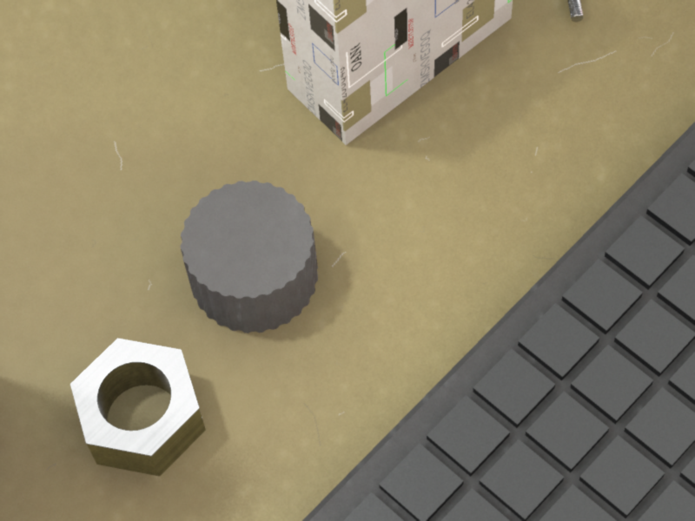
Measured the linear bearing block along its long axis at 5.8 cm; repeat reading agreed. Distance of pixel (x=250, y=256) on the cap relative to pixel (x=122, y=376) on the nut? around 5 cm
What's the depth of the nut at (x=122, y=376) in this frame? around 46.7 cm
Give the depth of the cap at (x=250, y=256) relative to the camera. around 46.7 cm
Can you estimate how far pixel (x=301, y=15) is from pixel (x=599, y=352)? around 12.7 cm
